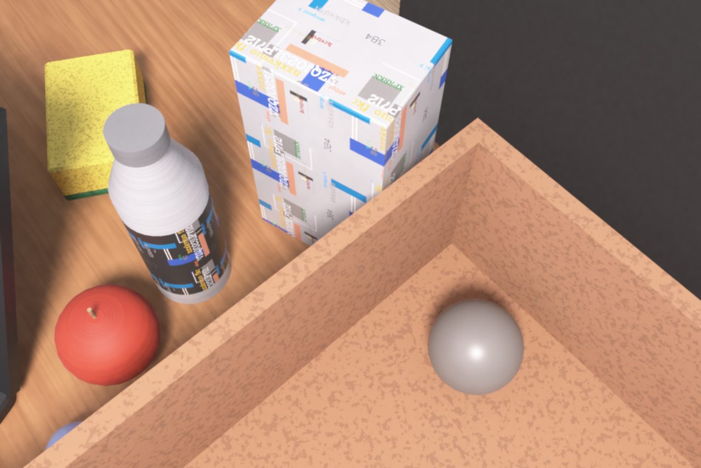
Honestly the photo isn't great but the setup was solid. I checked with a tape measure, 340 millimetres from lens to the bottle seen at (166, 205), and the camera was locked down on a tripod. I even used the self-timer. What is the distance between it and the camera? 340 millimetres
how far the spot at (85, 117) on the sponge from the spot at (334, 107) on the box 211 millimetres
